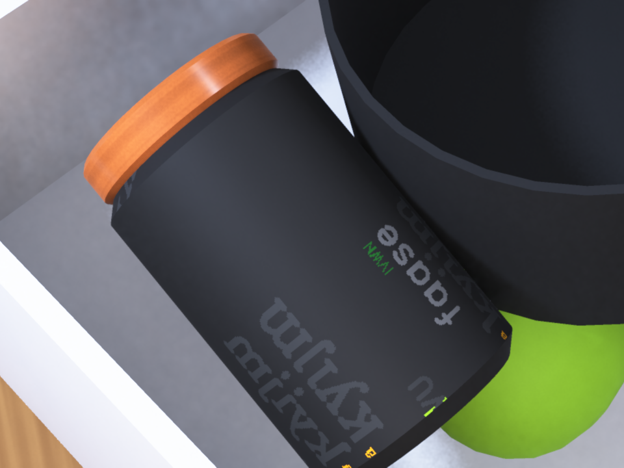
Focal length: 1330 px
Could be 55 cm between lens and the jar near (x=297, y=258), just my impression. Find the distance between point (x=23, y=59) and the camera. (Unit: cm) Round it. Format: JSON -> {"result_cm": 50}
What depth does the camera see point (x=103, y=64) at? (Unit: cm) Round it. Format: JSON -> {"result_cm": 54}
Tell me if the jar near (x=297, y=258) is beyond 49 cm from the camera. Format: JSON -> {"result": false}
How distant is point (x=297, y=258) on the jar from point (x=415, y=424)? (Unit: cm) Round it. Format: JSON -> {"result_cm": 6}
